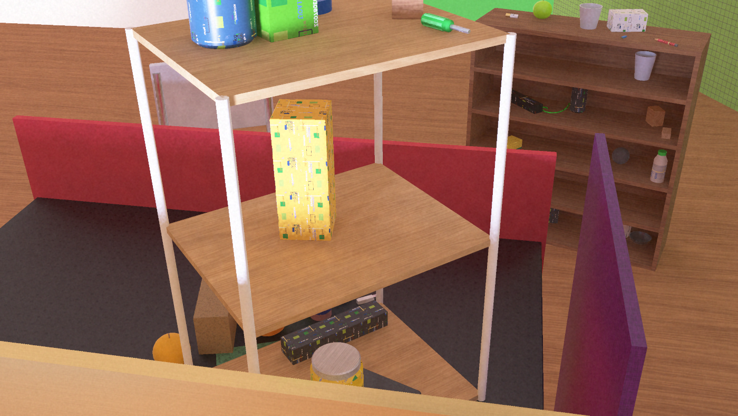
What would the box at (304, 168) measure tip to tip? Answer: 20.9 cm.
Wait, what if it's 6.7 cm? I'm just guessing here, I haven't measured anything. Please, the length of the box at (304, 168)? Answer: 20.9 cm.
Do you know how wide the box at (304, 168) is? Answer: 8.7 cm.
